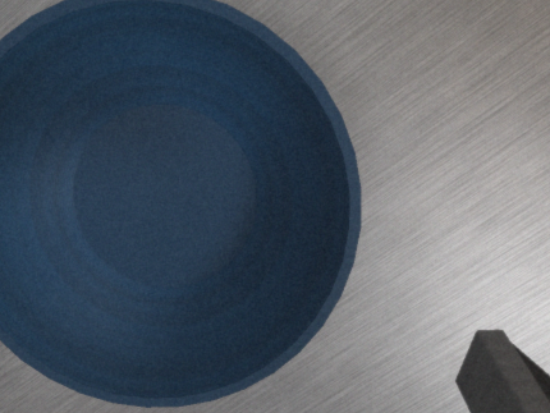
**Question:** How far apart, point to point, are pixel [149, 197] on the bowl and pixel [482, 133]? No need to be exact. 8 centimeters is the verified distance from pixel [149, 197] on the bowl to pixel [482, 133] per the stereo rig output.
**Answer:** 8 centimeters

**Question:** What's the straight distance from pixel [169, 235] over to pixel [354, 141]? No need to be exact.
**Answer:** approximately 5 centimeters

